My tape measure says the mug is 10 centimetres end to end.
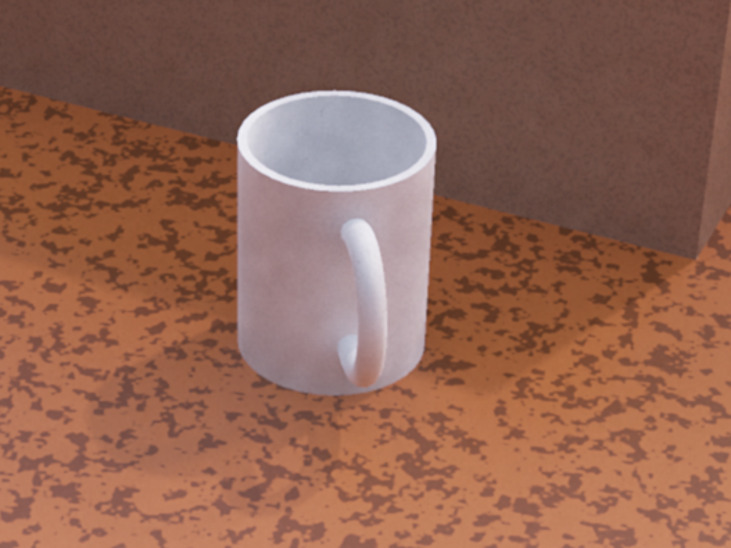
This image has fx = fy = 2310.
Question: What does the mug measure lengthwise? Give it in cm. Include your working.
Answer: Real size = 10.0 cm (your figure)
There's nothing to calculate: the length is 10.0 cm.
